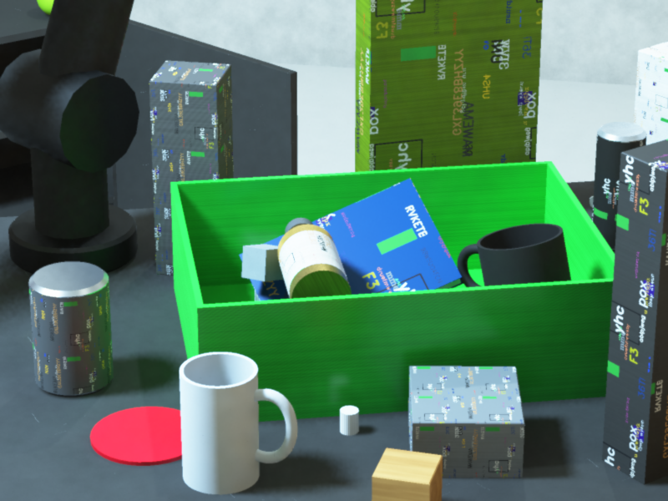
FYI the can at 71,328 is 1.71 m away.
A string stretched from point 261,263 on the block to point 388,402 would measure 0.18 m.
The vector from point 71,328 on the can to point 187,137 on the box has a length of 0.27 m.
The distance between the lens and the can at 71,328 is 1.71 m.
